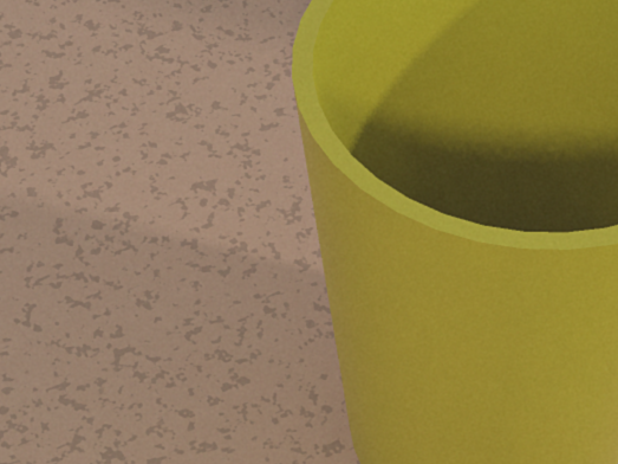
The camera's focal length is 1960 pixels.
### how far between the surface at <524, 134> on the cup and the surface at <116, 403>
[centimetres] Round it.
9 centimeters

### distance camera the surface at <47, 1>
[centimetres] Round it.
Roughly 42 centimeters from the viewpoint.

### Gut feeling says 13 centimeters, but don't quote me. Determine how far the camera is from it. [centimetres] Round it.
Somewhere near 42 centimeters.

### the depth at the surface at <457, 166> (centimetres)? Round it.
The depth is 34 centimeters.

